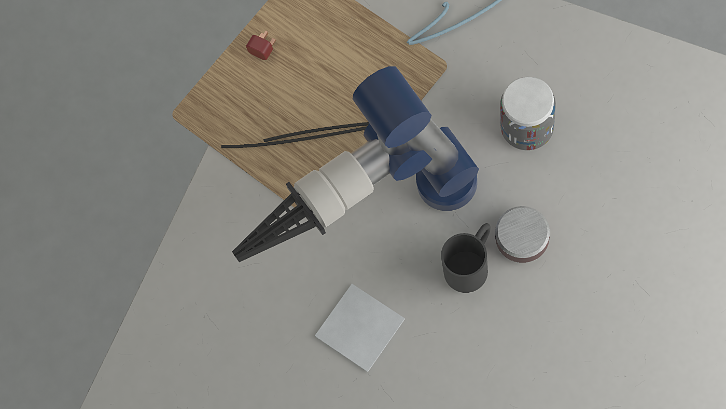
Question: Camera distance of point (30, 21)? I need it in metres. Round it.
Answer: About 3.5 metres

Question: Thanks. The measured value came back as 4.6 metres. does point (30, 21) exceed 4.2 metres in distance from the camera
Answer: Yes

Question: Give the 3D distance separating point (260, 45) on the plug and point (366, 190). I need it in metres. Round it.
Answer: About 0.6 metres

